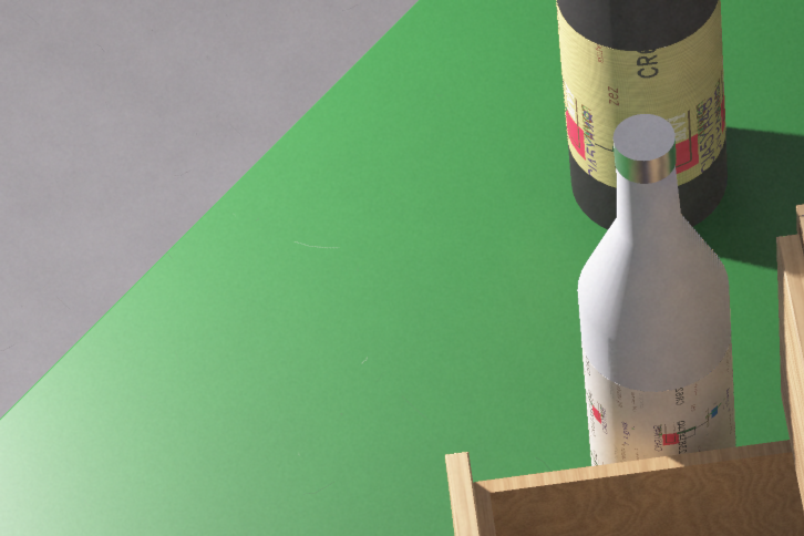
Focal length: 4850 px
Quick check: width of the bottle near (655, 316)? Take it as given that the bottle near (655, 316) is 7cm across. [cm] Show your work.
Actual size ≈ 7.0 cm (given)
There's nothing to calculate: the width is 7.0 cm.
